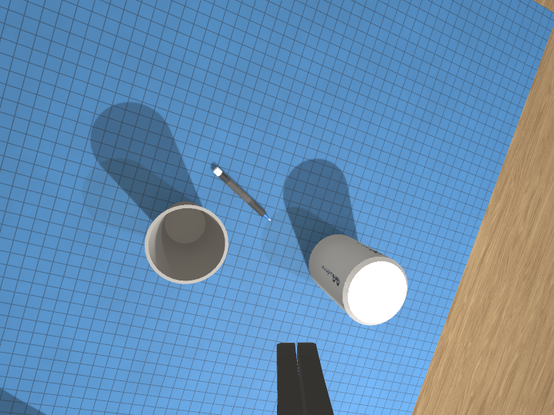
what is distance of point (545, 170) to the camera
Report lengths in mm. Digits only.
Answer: 1468
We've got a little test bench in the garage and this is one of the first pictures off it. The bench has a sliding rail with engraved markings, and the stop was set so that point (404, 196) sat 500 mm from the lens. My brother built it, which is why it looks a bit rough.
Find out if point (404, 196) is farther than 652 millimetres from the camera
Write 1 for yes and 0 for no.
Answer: 0
